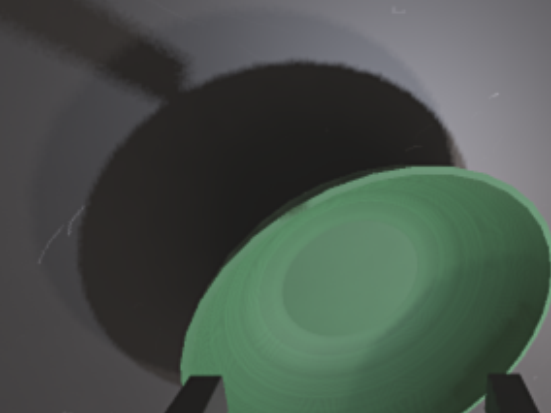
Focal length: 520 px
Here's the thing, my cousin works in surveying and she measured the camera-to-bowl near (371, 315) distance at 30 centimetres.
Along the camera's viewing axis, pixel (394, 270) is 28.7 centimetres out.
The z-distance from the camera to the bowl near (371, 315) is 30 centimetres.
